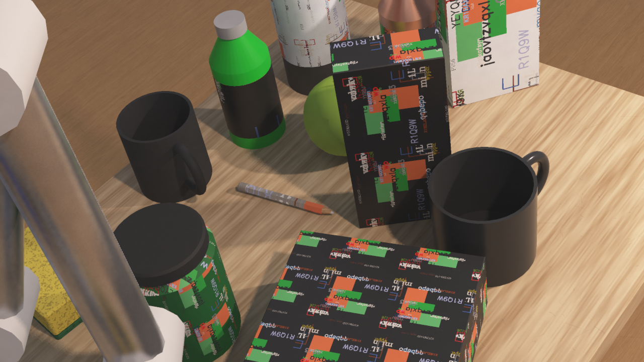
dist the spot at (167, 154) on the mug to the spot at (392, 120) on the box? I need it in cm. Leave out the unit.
23.3
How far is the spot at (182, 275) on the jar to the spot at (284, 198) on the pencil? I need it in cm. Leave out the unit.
21
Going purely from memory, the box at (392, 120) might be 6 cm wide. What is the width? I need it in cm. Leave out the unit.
8.9
